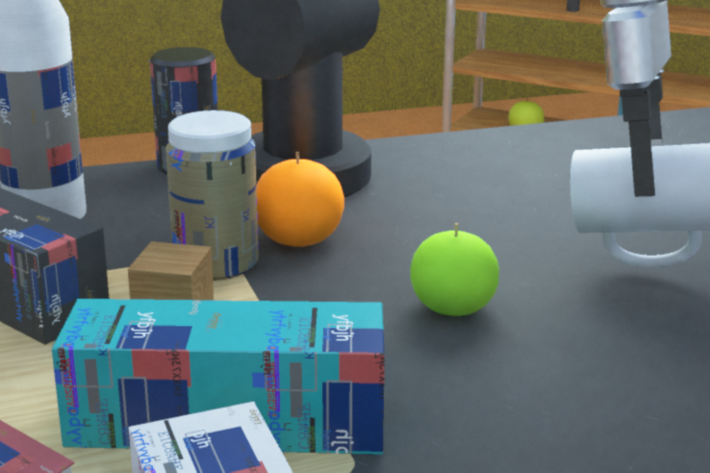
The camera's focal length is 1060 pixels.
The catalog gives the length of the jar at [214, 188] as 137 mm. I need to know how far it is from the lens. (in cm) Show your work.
True size = 13.7 cm (from the question)
Edge pixels: (208, 110), (218, 279)
Size in pixels = √((218 - 208)² + (279 - 110)²) = 169 px
Depth = focal length × true size / size in pixels = 1060 × 13.7 / 169 = 85.9 cm
